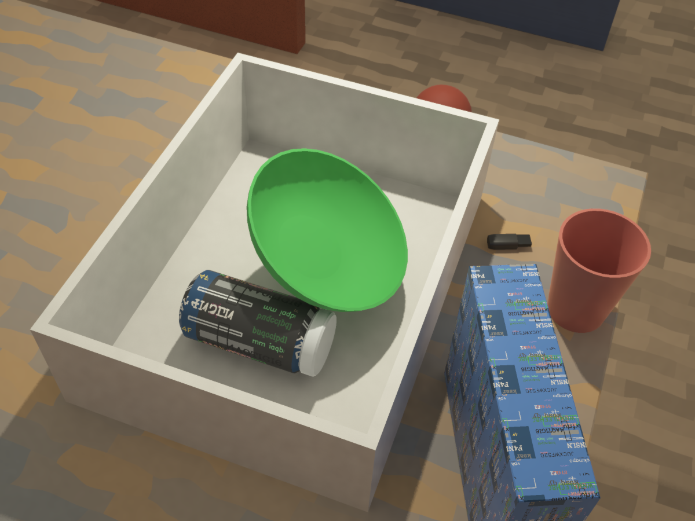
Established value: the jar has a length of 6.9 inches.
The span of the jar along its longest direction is 6.9 inches.
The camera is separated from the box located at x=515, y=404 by 27.2 inches.
